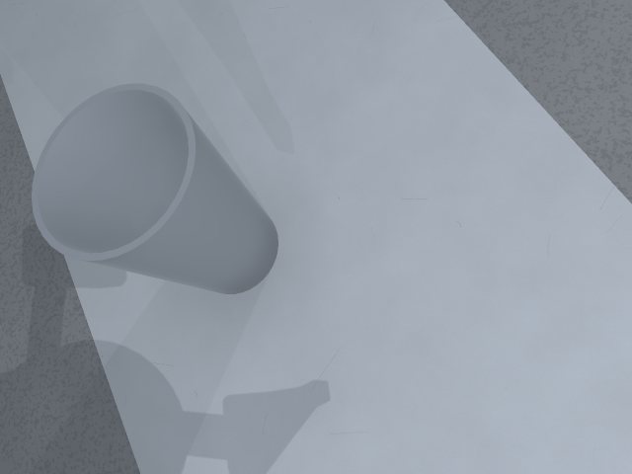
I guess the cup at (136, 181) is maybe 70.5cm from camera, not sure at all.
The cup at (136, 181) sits 28.3cm from the camera.
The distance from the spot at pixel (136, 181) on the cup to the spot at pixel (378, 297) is 13.3cm.
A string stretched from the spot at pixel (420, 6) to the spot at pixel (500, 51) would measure 5.8cm.
